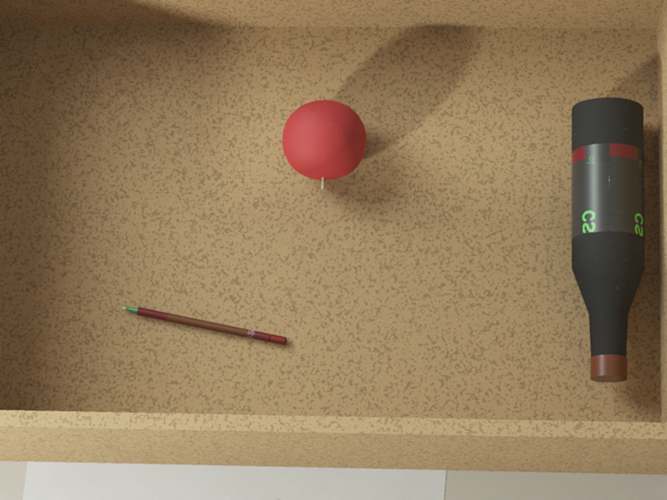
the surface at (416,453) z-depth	1.57 metres
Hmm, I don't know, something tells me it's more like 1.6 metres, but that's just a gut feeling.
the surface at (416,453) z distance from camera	1.57 metres
